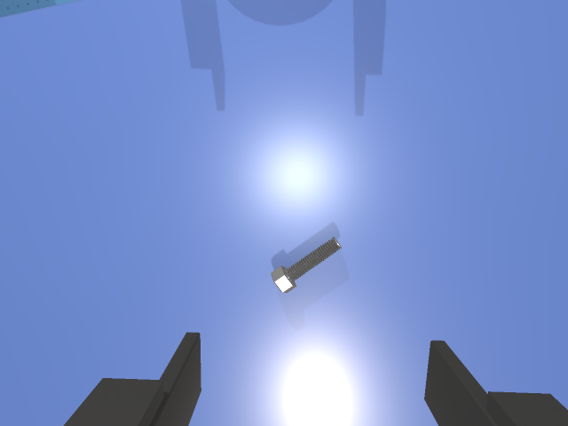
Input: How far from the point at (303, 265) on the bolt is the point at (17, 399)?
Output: About 246 mm, straight-line.
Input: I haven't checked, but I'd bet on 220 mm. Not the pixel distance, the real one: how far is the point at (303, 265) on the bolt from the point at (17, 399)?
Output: About 246 mm.
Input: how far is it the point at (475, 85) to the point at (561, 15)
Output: The distance is about 61 mm.
